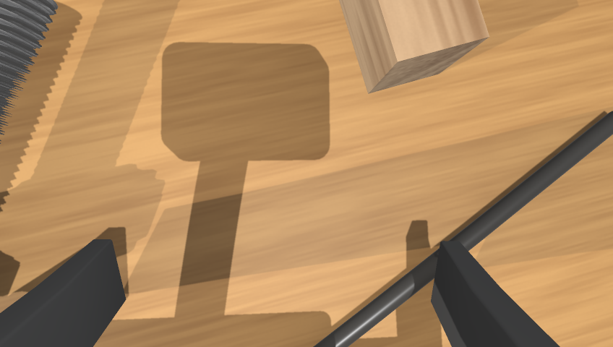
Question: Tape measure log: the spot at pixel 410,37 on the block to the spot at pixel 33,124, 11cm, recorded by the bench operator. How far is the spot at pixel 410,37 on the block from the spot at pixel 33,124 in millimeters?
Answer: 110 mm

